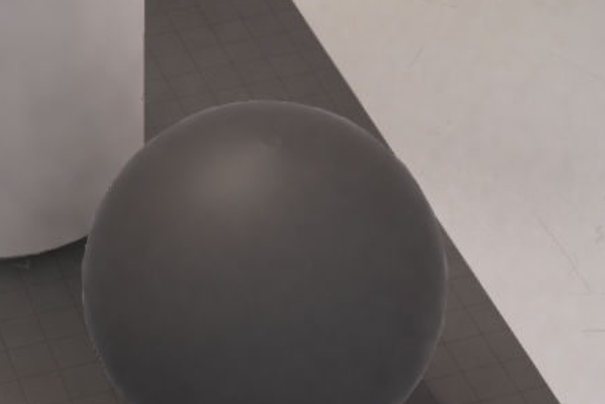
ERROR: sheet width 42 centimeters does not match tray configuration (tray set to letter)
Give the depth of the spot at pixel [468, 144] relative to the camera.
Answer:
44.9 centimeters
